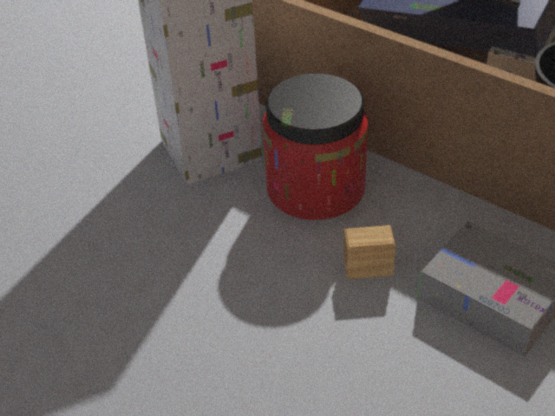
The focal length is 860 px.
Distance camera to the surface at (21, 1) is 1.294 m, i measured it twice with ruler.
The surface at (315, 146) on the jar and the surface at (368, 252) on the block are 0.117 m apart.
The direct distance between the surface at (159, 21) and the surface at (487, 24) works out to 0.424 m.
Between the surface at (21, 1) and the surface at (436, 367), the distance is 0.865 m.
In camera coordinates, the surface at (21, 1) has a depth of 1.294 m.
